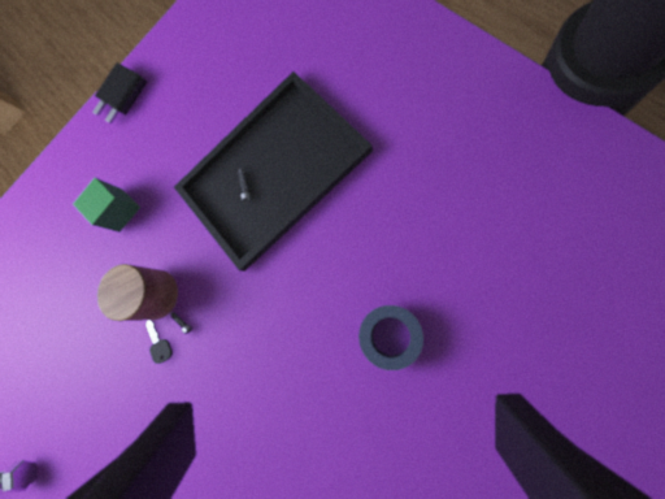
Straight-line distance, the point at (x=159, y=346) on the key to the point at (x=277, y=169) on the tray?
8.2 in

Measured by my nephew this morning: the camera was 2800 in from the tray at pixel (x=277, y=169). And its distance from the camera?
About 14 in, going by the photo. Is 2800 in a typo?

